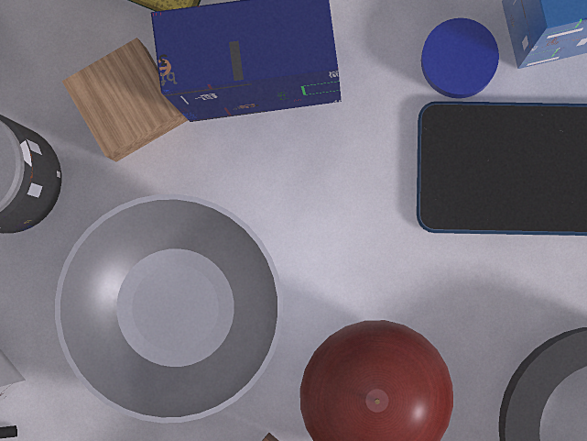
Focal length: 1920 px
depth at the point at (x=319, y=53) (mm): 932
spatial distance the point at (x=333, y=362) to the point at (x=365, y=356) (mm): 18
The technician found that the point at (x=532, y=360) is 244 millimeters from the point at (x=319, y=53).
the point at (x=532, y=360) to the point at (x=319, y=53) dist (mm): 244
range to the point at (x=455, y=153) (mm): 1179
